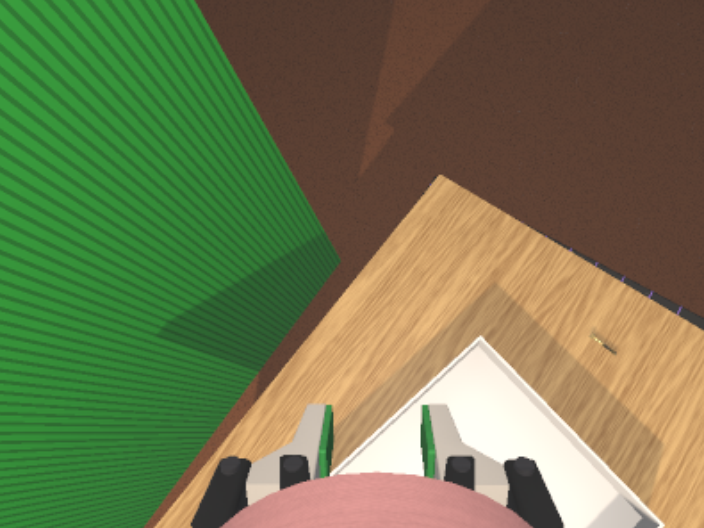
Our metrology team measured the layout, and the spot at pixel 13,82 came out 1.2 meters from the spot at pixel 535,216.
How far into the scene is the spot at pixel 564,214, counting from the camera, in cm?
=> 128.3
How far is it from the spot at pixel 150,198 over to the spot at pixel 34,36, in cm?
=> 24.5
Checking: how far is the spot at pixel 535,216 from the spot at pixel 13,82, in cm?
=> 120
